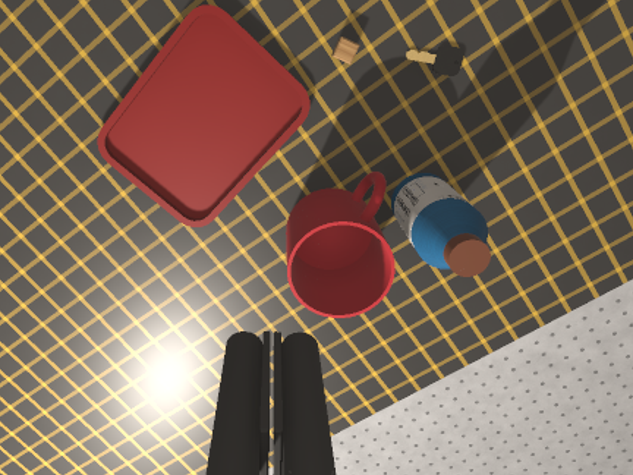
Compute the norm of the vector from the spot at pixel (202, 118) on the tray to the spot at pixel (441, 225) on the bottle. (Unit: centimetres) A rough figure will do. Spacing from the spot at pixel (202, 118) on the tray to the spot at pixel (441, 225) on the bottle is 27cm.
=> 27cm
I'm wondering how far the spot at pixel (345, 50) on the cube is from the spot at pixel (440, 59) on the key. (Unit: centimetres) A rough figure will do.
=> 10cm
